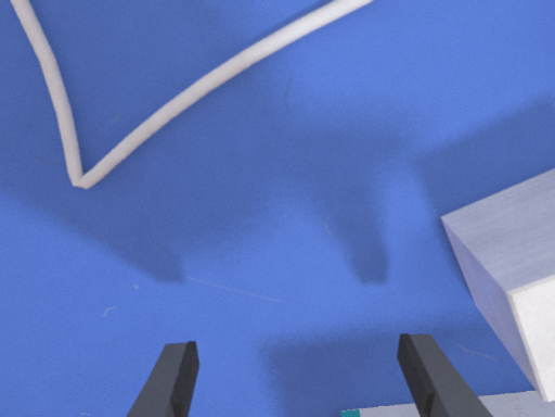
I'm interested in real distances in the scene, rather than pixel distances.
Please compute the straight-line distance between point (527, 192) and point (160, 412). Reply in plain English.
Somewhere around 11.2 centimetres.
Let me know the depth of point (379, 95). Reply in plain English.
I'd say 9.8 centimetres.
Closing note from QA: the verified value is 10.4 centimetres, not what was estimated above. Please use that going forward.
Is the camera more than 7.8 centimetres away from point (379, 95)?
Yes
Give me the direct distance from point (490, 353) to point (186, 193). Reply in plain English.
Straight line: 13.4 centimetres.
